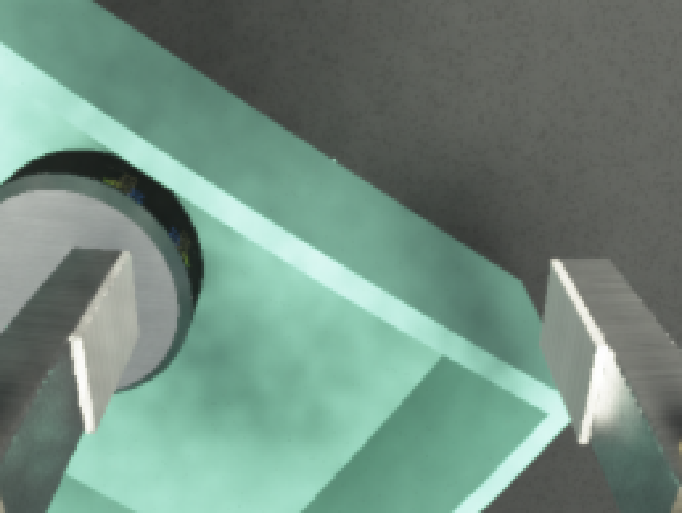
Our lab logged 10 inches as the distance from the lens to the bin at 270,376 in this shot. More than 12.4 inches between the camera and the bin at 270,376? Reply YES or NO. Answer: NO
